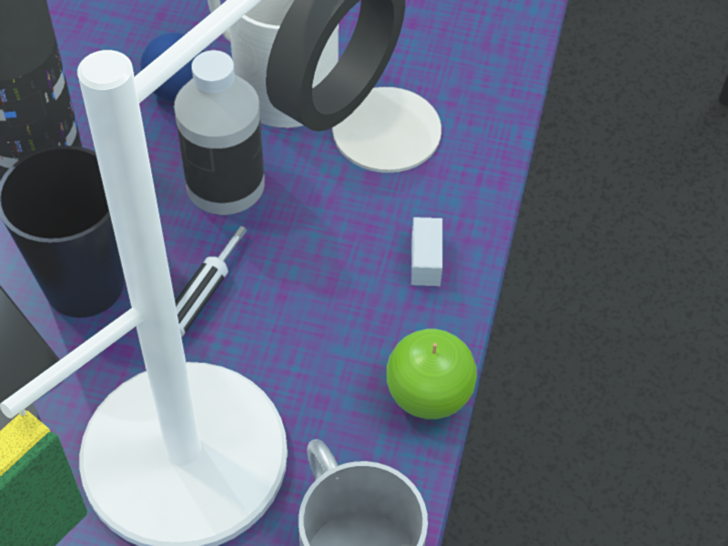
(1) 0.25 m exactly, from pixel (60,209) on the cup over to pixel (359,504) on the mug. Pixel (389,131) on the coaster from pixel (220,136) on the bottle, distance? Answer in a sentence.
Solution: It comes to 0.142 m.
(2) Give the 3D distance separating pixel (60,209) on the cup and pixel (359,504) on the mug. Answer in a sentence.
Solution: I get 0.25 m.
